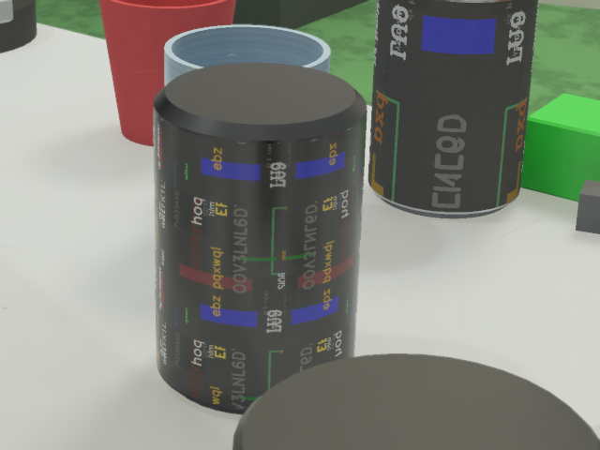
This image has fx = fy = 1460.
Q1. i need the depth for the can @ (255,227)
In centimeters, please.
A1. 48.5 centimetres.

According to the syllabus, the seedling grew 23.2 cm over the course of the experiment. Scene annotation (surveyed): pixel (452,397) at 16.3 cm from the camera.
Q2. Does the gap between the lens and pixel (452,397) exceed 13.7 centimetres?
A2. Yes.

